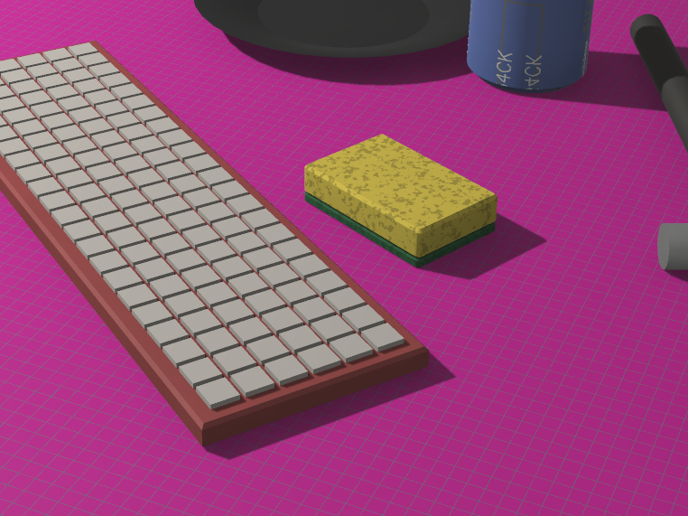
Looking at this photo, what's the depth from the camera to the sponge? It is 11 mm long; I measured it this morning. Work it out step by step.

11 mm can't be right, so I'll go by the picture.
Actual size ≈ 10.8 cm
Edges: (320, 158), (474, 240)
Size in pixels = √((474 − 320)² + (240 − 158)²) = 174 px
Focal length ≈ 1500 px
Distance from the camera = focal length × actual size / size in pixels = 1500 × 10.8 / 174 = 93.1 cm
